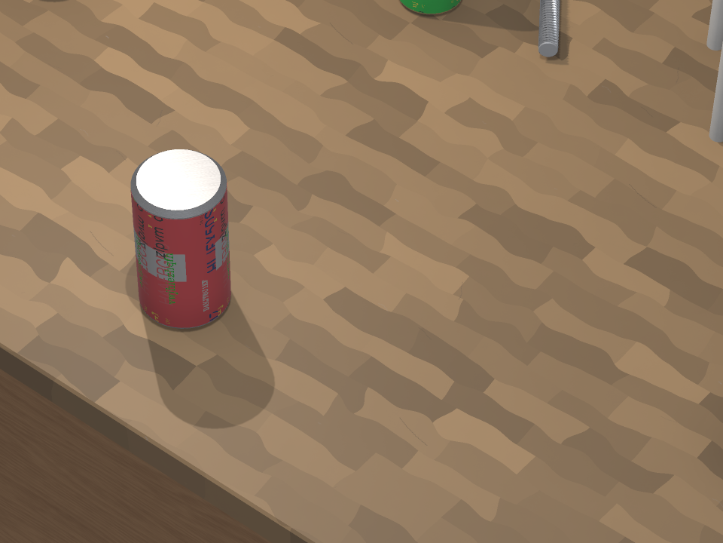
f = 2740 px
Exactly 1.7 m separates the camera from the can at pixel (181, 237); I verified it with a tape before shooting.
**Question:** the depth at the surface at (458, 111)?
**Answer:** approximately 1.9 m

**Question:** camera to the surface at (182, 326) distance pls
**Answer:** approximately 1.76 m

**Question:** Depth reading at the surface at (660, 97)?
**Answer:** approximately 1.92 m

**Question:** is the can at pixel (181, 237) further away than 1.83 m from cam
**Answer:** no

